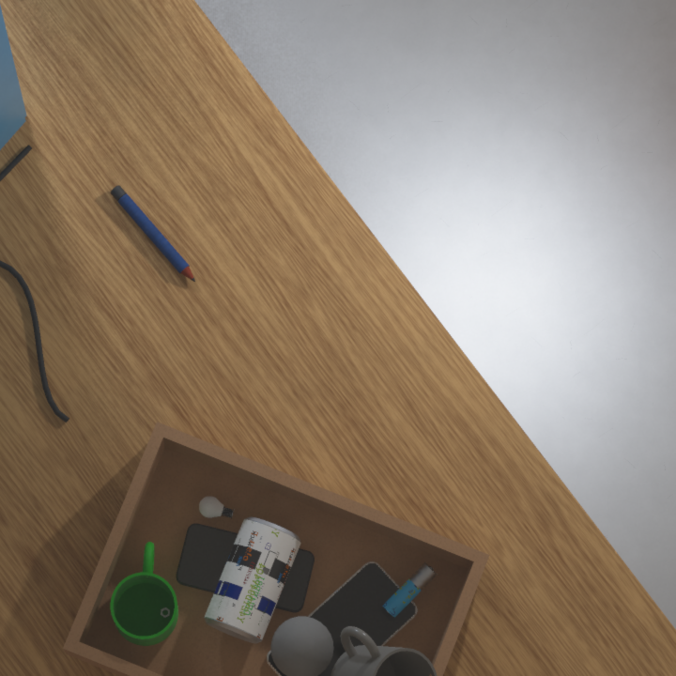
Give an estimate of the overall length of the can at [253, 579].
It comes to about 0.12m.
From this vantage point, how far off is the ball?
Depth: 2.99m.
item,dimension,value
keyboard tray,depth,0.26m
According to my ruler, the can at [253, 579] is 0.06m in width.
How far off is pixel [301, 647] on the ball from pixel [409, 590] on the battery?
I get 0.13m.
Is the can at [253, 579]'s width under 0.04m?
no
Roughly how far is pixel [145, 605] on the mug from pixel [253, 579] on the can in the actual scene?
Straight line: 0.12m.
